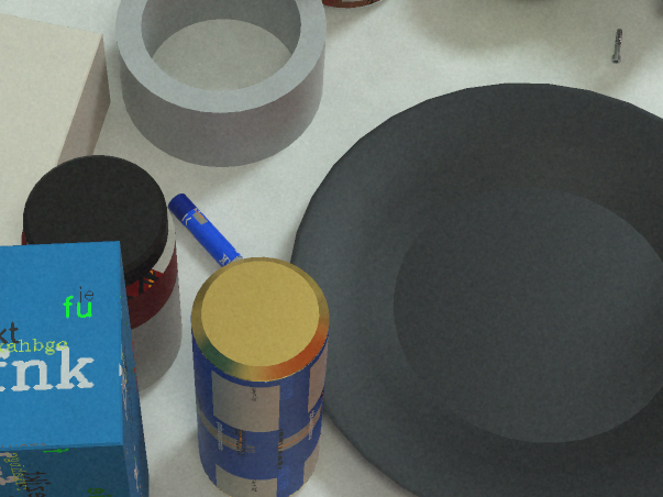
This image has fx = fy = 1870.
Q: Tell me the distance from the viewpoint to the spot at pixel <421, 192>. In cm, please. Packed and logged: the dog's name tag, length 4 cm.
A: 89 cm
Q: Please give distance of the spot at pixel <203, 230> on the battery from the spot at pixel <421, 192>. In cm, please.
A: 10 cm
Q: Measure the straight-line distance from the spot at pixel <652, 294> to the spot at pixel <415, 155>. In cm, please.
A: 13 cm
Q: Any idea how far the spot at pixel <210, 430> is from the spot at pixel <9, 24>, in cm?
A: 23 cm
